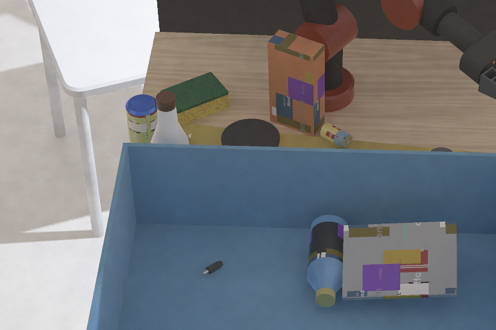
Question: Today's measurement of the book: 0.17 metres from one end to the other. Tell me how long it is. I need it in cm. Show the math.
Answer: Physical size: about 17.0 cm (from the question)
So the length is 17.0 cm.
